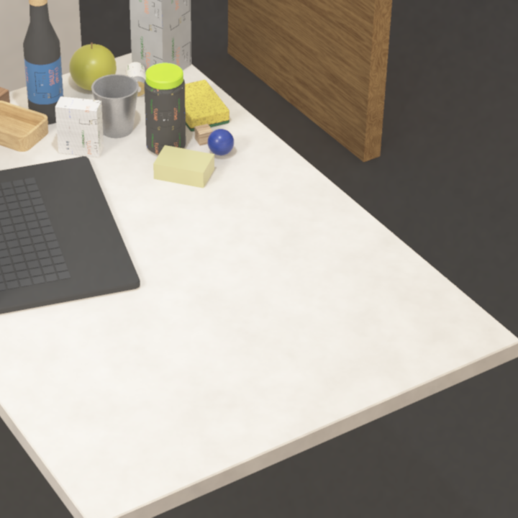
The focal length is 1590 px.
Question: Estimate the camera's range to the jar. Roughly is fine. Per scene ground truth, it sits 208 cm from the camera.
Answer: 208 cm

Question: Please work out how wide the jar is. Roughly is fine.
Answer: 5 cm

